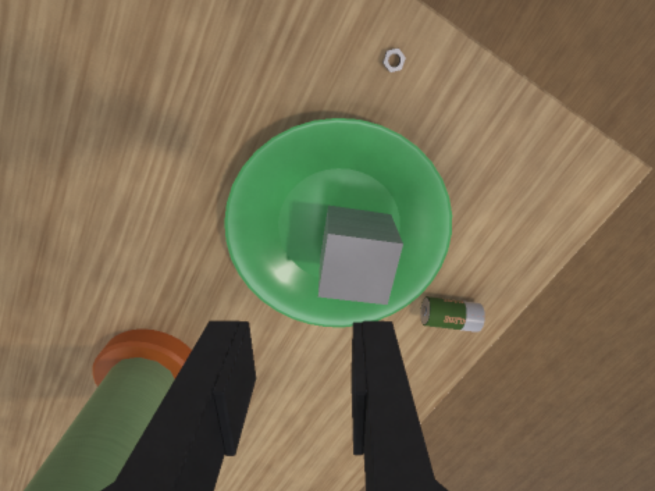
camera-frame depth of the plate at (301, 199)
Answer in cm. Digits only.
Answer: 28.9
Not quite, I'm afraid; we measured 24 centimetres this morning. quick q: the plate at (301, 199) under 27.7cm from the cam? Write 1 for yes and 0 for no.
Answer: 1
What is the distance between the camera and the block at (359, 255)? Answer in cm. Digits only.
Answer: 20.6
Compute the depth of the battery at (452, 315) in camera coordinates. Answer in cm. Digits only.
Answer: 25.9
